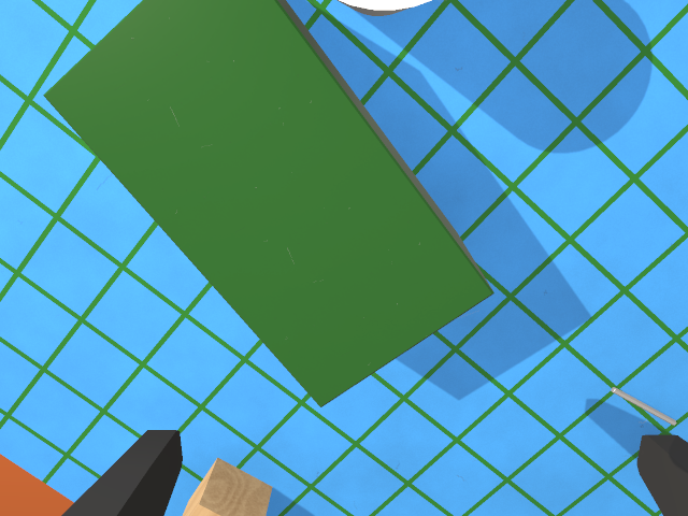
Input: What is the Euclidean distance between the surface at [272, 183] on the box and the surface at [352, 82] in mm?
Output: 102 mm
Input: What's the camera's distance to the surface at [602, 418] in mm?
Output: 326 mm
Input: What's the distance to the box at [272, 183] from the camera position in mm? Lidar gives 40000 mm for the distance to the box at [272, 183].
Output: About 197 mm, going by the photo. Is 40000 mm a typo?
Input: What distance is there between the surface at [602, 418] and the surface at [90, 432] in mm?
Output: 318 mm
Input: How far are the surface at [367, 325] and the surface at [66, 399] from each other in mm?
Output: 229 mm
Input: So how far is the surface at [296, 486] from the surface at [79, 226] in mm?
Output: 208 mm
